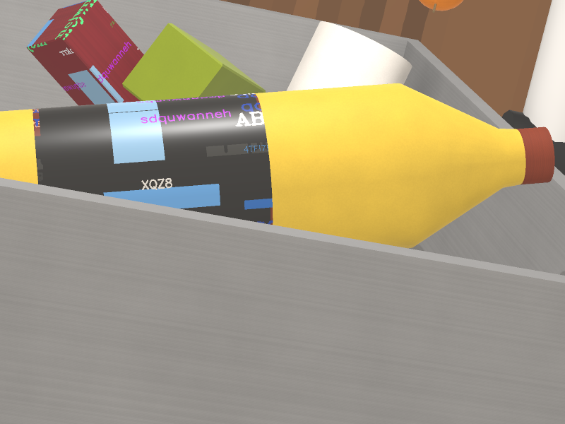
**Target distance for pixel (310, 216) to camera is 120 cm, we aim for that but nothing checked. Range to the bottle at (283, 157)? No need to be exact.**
Along the camera's viewing axis, the bottle at (283, 157) is 83 cm out.

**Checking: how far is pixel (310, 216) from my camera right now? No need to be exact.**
Measured from the camera, pixel (310, 216) is 84 cm away.

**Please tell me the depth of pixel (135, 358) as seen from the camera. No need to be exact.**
Measured from the camera, pixel (135, 358) is 74 cm away.

